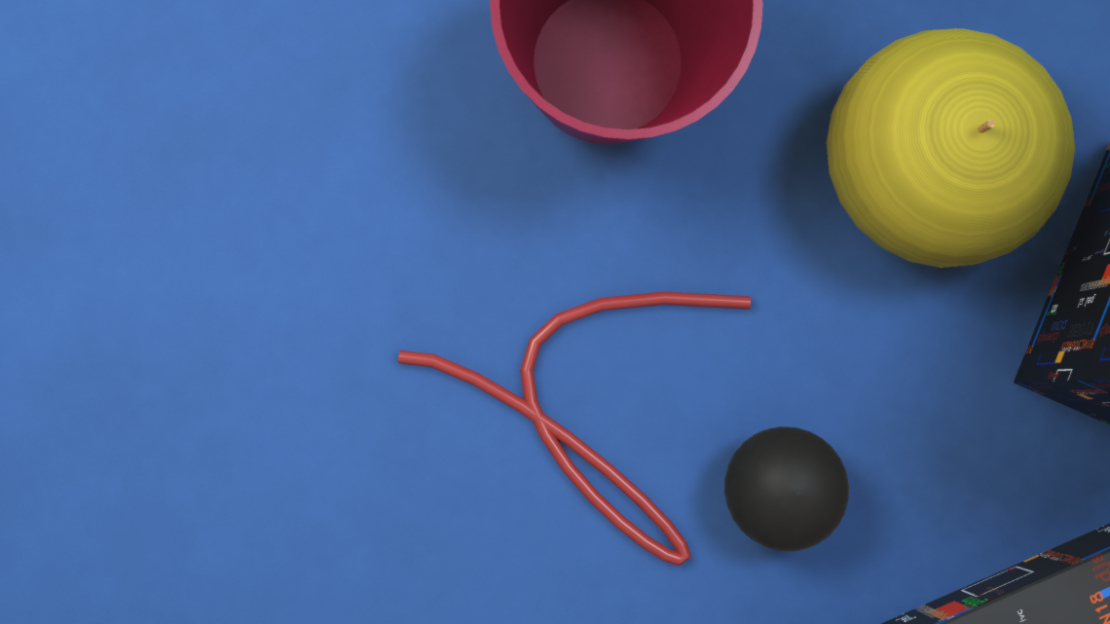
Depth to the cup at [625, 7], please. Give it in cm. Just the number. 58.7
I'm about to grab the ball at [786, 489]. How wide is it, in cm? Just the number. 4.2
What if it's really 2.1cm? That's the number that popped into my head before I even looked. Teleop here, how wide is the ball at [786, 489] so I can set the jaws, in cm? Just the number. 4.2
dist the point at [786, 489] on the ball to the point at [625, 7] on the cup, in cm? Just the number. 18.6
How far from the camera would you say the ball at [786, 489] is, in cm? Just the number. 52.8
